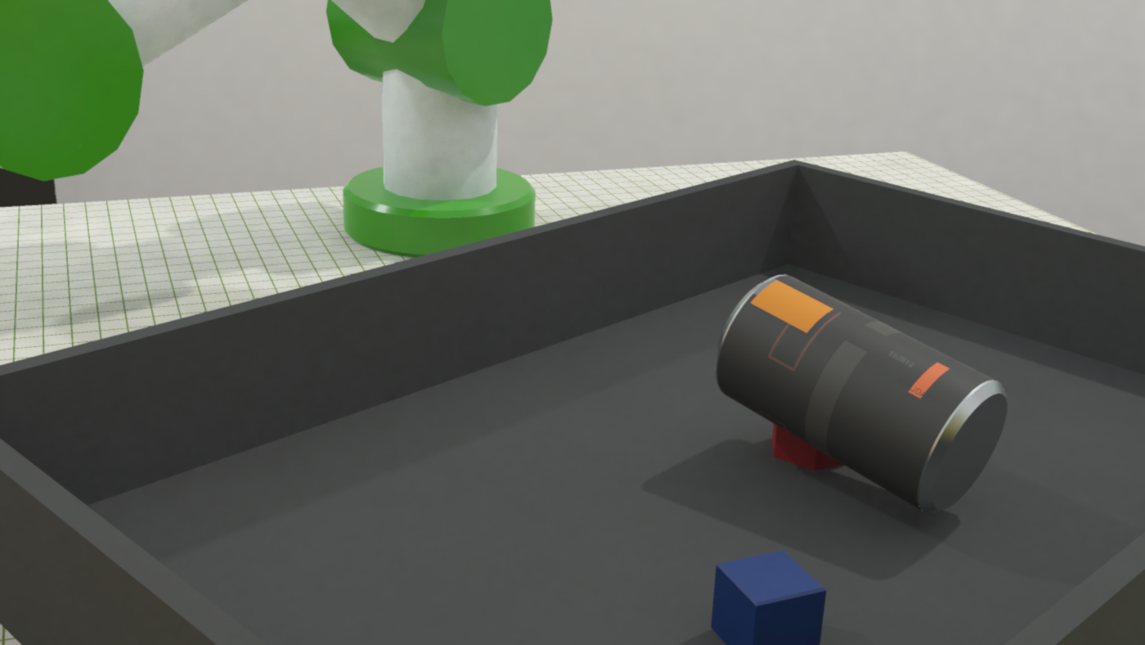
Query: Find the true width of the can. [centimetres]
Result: approximately 6.4 cm
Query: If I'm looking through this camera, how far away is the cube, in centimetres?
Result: approximately 49.5 cm
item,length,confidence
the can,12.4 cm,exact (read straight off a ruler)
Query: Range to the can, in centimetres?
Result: approximately 55 cm
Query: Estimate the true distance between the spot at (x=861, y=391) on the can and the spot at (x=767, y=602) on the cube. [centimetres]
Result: approximately 12.3 cm
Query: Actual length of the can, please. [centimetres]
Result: 12.4 cm
